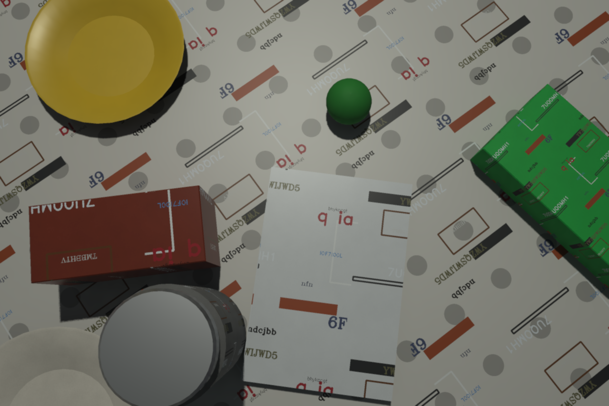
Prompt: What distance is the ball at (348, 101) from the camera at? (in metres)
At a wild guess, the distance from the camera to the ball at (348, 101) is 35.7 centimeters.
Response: Approximately 0.473 m

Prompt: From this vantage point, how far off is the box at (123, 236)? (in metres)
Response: Approximately 0.421 m

